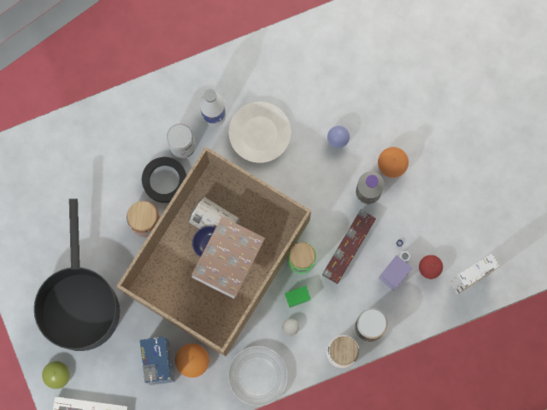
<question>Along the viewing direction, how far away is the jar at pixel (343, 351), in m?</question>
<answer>around 3.73 m</answer>
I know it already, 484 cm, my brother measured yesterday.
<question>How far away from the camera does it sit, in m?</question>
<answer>4.84 m</answer>
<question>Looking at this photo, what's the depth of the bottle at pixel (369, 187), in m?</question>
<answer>around 4.87 m</answer>
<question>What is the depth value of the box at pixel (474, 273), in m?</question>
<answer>around 4.78 m</answer>
